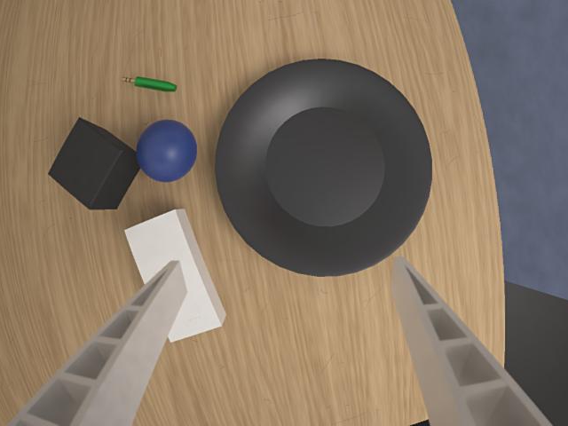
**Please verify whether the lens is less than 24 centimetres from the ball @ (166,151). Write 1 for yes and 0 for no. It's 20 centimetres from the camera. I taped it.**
1

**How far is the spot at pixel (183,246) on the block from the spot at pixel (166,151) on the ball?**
6 centimetres

